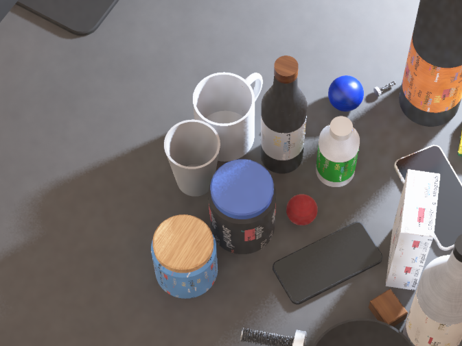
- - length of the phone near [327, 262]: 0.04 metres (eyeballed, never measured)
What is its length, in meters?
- 0.14 metres
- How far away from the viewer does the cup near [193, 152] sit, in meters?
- 1.66 metres
